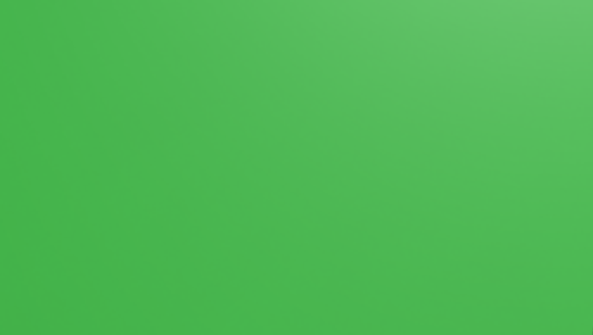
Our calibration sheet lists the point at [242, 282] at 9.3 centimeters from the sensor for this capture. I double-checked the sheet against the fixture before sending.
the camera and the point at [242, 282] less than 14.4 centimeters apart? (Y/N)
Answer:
Y
